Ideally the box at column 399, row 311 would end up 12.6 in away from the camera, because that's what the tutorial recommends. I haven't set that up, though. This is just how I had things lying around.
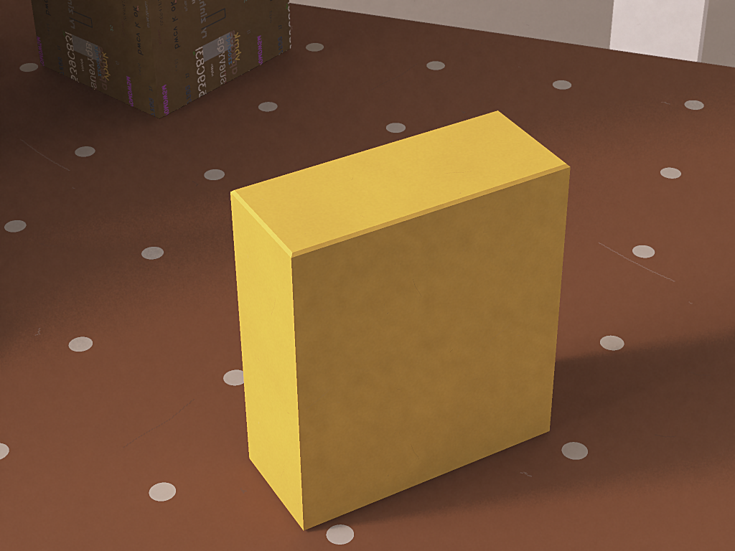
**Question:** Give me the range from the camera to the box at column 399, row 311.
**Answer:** About 15.8 in

